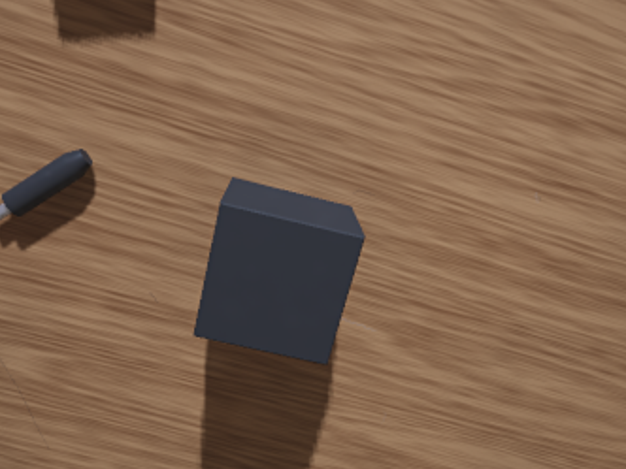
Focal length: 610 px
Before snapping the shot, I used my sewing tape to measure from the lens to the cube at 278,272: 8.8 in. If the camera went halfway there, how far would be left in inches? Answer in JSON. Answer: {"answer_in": 4.4}
